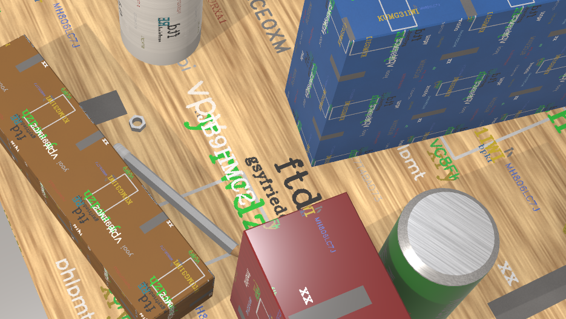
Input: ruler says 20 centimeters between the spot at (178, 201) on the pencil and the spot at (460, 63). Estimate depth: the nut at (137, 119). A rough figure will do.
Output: 63 centimeters
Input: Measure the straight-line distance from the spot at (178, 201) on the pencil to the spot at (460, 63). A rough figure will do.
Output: 20 centimeters
